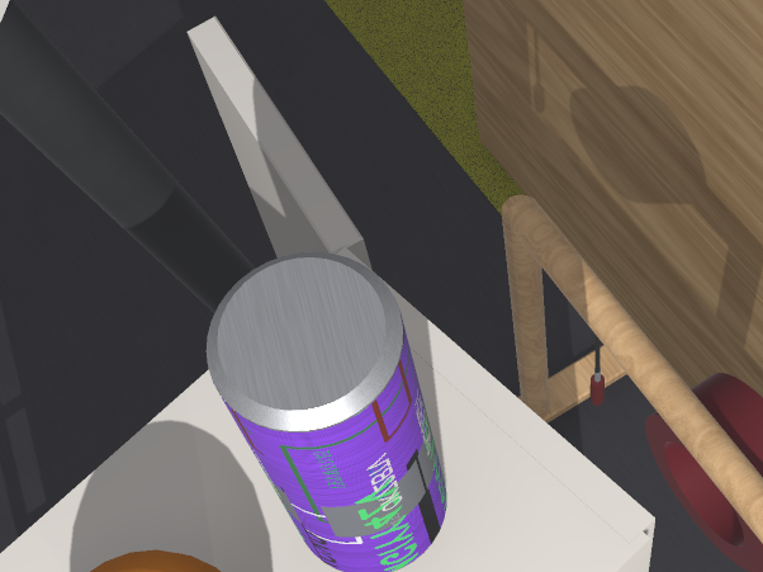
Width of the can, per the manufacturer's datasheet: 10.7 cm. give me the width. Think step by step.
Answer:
Physical size = 10.7 cm (from the question)
No estimate is needed, so the answer is 10.7 cm.
